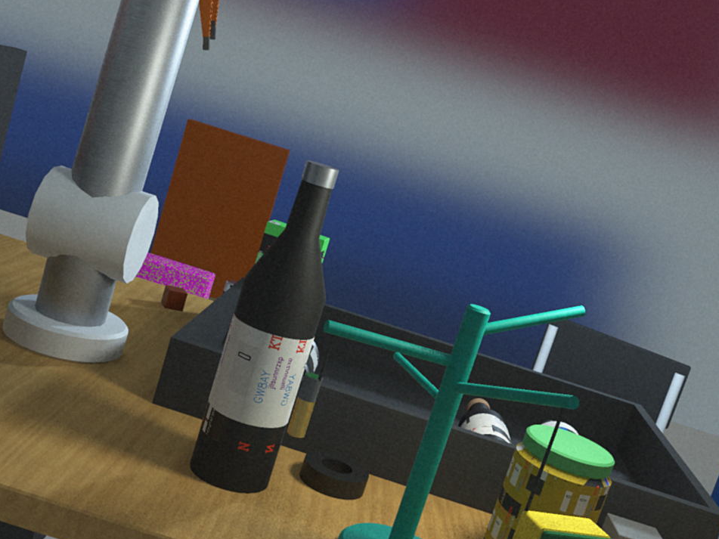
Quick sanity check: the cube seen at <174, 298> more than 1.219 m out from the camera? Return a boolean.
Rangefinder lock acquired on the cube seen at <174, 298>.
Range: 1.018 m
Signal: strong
false
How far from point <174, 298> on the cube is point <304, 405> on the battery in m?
0.499 m
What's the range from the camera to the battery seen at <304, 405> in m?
0.549 m
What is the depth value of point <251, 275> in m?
0.623 m
